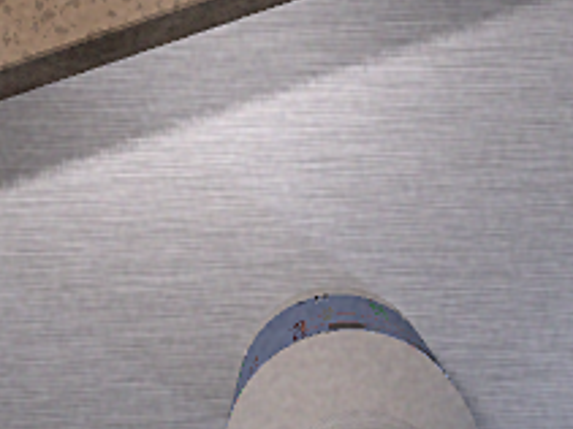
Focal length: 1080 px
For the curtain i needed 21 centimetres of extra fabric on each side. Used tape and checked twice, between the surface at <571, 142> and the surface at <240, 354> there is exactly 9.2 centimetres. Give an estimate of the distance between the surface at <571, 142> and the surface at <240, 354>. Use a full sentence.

Measured point to point, the surface at <571, 142> and the surface at <240, 354> are 9.2 centimetres apart.

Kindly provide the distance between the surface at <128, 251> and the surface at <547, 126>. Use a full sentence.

The vector from the surface at <128, 251> to the surface at <547, 126> has a length of 10.2 centimetres.

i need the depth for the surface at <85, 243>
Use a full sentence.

Measured from the camera, the surface at <85, 243> is 25.2 centimetres away.

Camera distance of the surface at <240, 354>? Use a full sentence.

The distance between the lens and the surface at <240, 354> is 25.3 centimetres.

